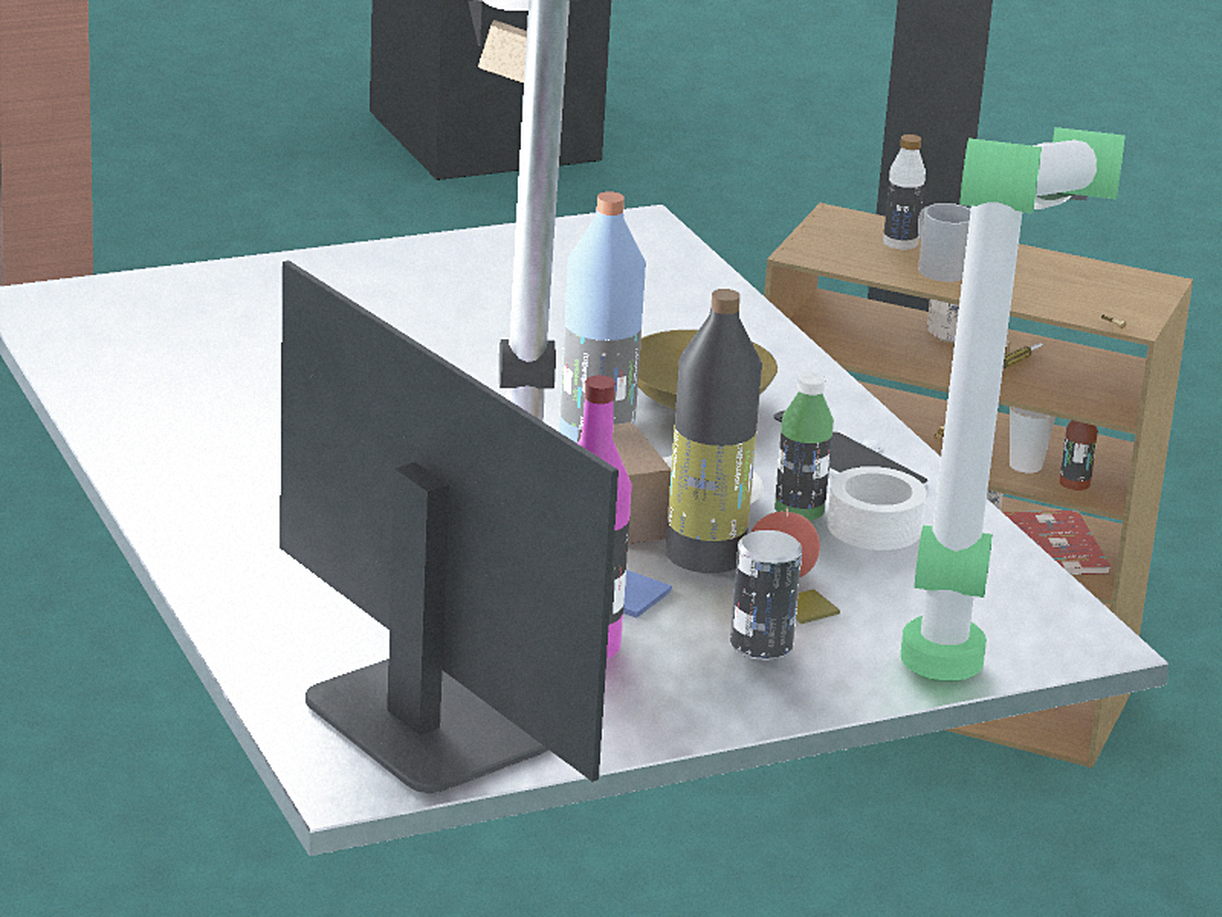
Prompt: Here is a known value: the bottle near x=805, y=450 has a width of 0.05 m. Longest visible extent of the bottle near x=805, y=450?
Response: 0.15 m.

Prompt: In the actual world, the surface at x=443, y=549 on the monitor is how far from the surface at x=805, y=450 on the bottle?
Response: 0.58 m.

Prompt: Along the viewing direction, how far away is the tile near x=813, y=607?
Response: 3.21 m.

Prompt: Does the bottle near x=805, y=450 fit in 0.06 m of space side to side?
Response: Yep.

